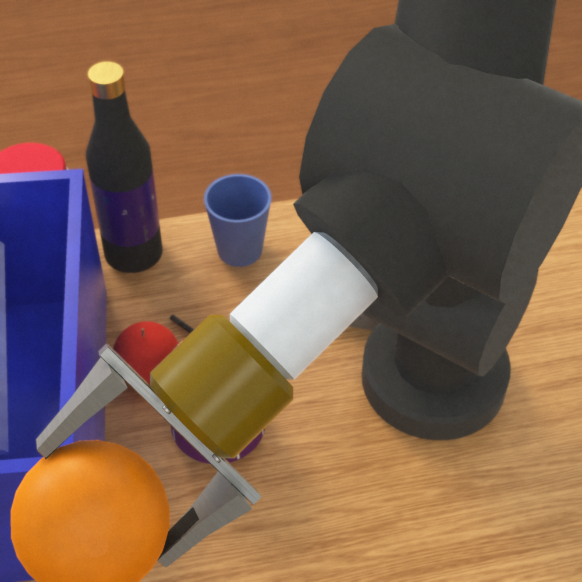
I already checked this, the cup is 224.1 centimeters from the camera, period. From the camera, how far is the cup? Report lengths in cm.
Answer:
224.1
